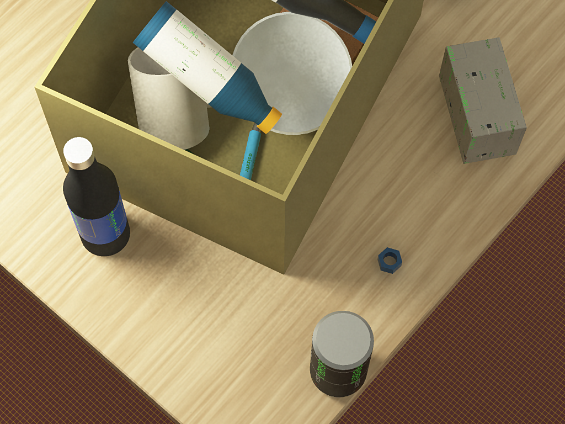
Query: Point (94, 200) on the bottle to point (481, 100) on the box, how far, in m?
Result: 0.48 meters
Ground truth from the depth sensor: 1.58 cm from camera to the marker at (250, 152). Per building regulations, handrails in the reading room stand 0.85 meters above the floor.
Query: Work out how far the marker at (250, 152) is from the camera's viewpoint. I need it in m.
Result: That 1.58 cm doesn't fit this picture. I'd estimate 1.58 meters.
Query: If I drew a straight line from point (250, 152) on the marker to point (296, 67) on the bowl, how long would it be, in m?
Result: 0.12 meters
